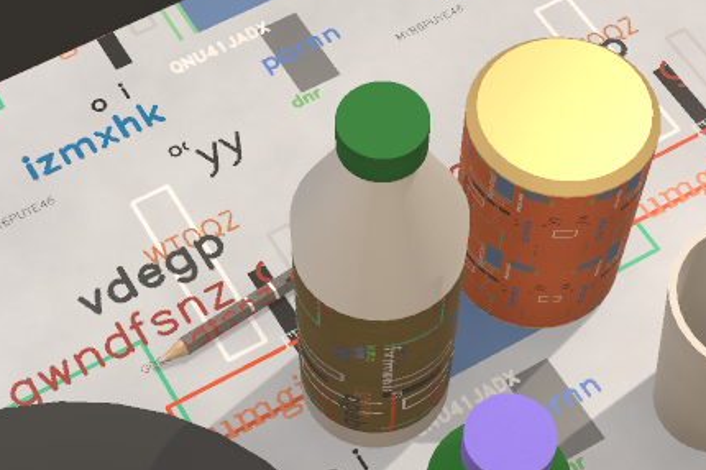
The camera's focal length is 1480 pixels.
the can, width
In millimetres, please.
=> 71 mm
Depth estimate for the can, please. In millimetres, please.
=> 541 mm
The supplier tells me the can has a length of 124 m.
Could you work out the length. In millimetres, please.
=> It looks closer to 124 mm, so I'd double-check that 124 m.
